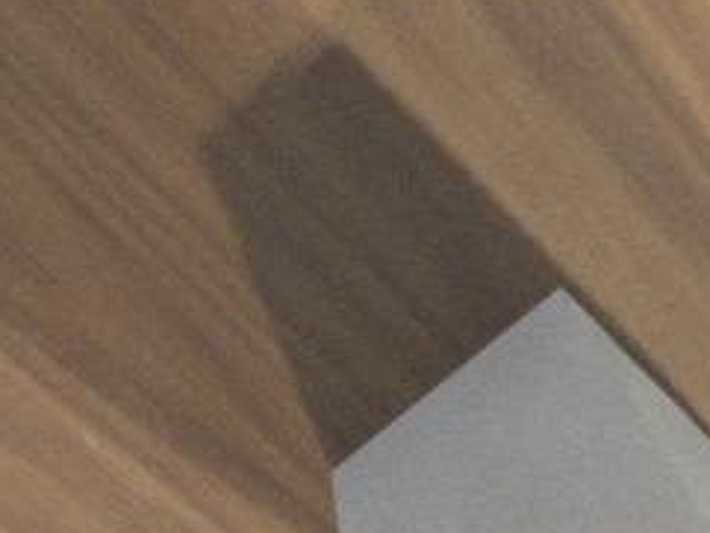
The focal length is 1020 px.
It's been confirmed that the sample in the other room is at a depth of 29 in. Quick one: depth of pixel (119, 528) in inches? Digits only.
7.9
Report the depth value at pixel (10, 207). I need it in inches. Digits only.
6.6
